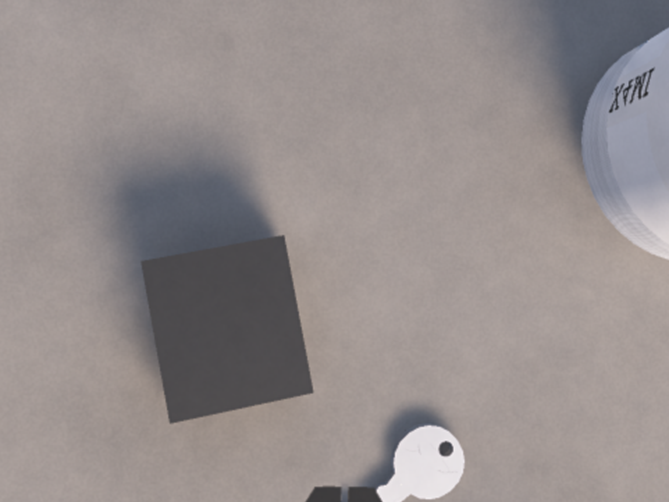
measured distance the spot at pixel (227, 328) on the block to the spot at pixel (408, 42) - 4 inches
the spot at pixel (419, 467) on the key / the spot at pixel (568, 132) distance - 4 inches
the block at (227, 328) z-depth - 7 inches
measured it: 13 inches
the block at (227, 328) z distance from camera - 13 inches
